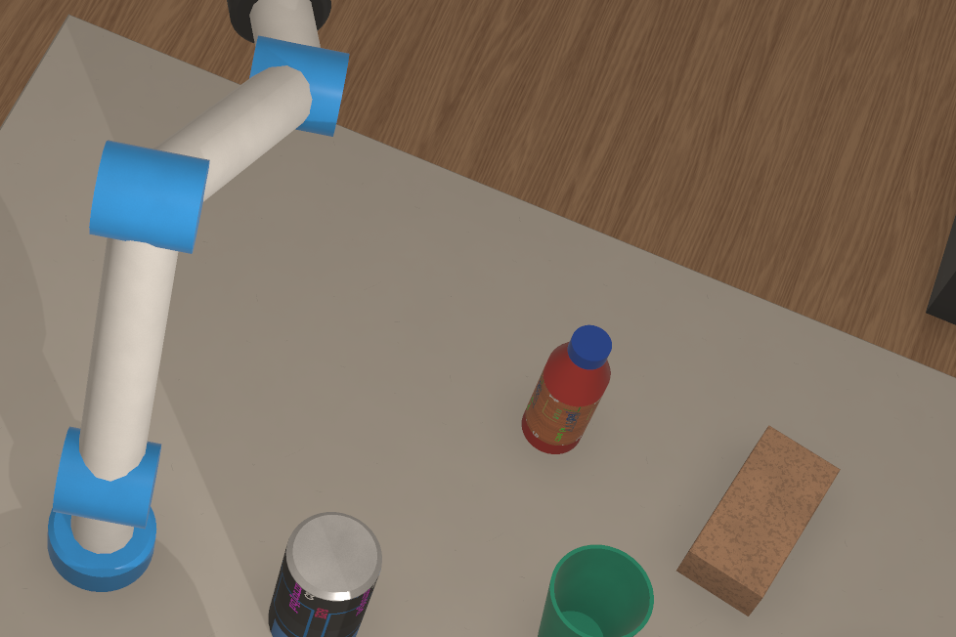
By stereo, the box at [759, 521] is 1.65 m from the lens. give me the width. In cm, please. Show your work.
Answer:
Distance ≈ 165.0 cm (given)
Endpoints: (722, 497), (795, 543)
Apparent size = sqrt((795 - 722)^2 + (543 - 497)^2) = 86 px
Focal length ≈ 2210 px
True size = distance * apparent size / focal length = 165.0 * 86 / 2210 = 6.4 cm
